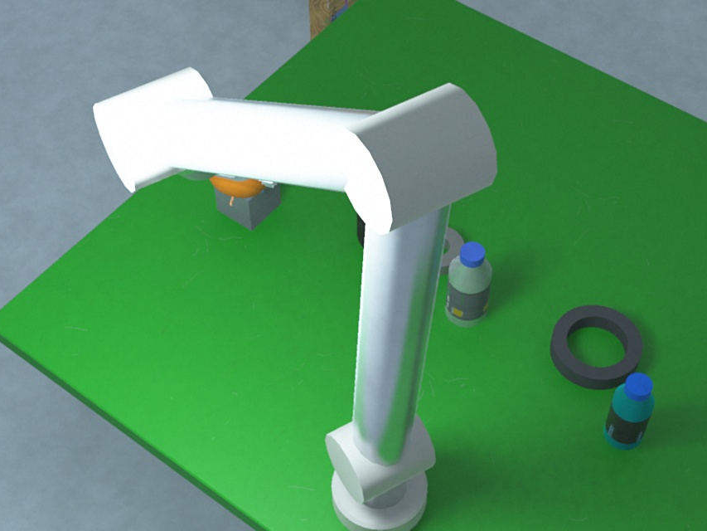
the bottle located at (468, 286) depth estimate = 147.7 centimetres
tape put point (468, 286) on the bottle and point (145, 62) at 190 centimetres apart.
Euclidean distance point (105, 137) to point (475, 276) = 54.7 centimetres
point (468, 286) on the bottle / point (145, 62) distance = 190 centimetres
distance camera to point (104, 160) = 293.1 centimetres
